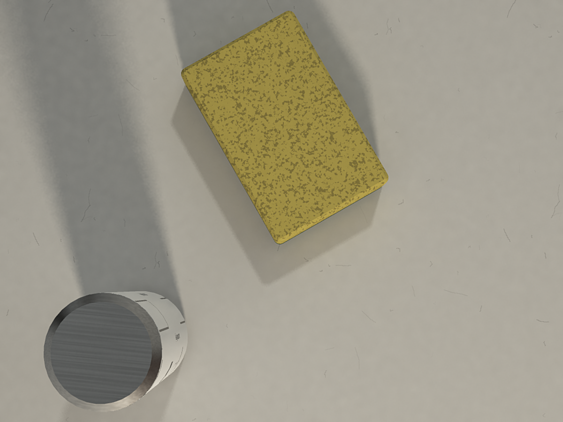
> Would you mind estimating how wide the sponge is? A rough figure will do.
7 centimeters
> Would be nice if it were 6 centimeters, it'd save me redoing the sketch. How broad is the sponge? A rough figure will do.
7 centimeters
